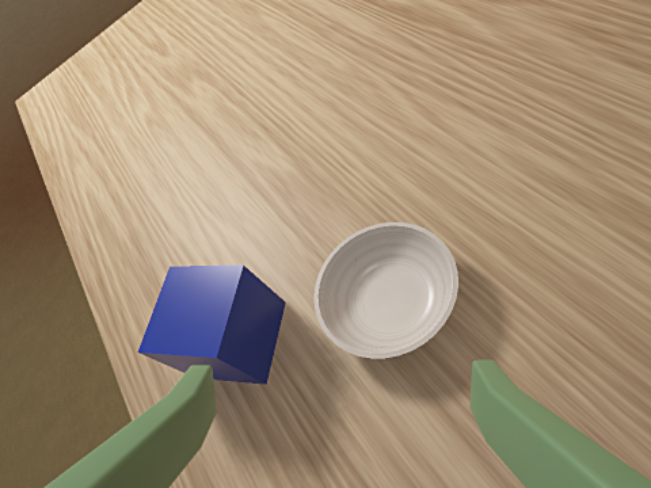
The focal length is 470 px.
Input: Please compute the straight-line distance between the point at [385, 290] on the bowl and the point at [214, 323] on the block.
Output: 11 centimetres
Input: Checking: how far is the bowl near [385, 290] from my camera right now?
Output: 31 centimetres
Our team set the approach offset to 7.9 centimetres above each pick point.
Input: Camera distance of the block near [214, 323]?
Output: 28 centimetres
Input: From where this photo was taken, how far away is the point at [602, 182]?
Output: 29 centimetres
